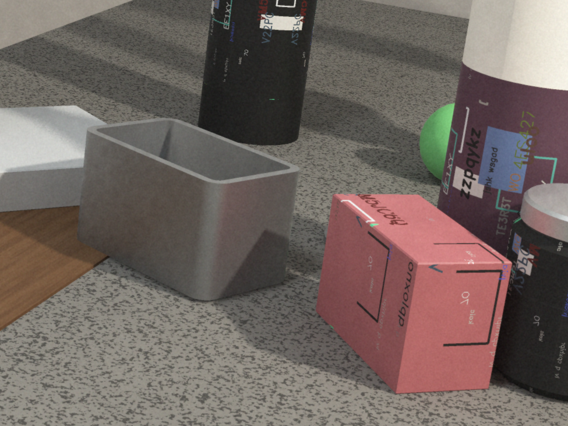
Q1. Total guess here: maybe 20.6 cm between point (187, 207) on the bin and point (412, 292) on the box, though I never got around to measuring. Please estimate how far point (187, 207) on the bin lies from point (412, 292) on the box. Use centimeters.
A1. Approximately 16.4 centimetres.

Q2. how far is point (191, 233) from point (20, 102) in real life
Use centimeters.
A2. Approximately 43.8 centimetres.

